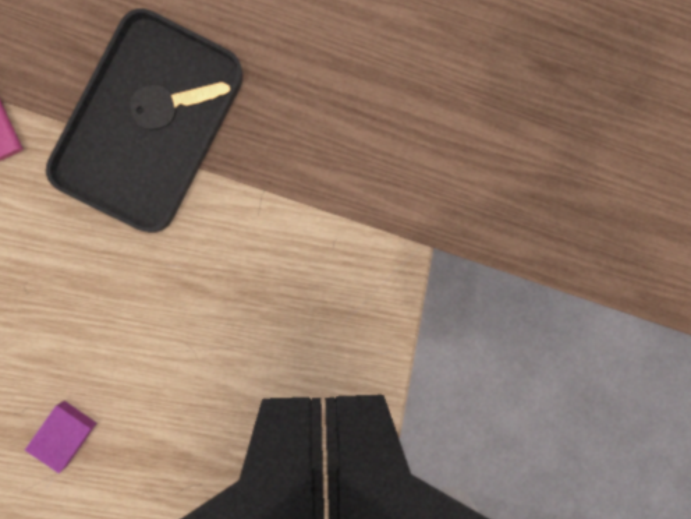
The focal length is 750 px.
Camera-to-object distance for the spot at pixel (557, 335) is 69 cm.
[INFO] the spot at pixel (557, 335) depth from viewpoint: 69 cm.
